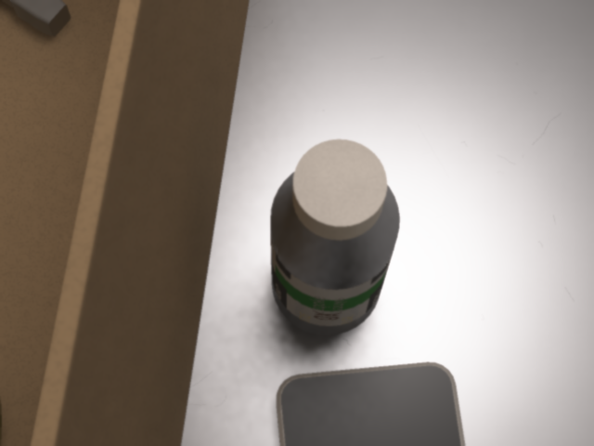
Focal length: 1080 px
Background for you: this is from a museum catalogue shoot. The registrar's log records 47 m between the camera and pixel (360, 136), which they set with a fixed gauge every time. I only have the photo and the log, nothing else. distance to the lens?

About 46.8 cm, going by the photo. Is 47 m a typo?

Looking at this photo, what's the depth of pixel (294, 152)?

~46.5 cm

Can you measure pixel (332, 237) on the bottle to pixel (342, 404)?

~9.6 cm

